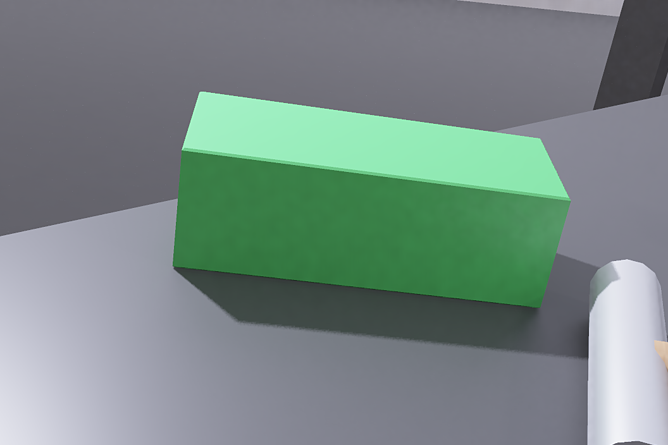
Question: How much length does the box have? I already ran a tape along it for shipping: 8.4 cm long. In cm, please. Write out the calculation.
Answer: Physical span = 8.4 cm (from the question)
There's nothing to calculate: the length is 8.4 cm.
